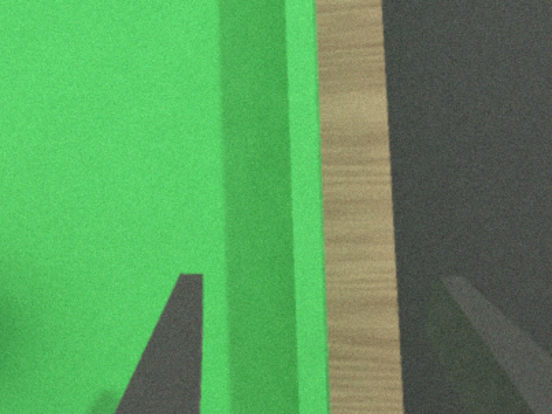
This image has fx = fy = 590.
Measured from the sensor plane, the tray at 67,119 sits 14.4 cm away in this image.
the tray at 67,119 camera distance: 14.4 cm
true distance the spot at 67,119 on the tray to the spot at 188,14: 4 cm
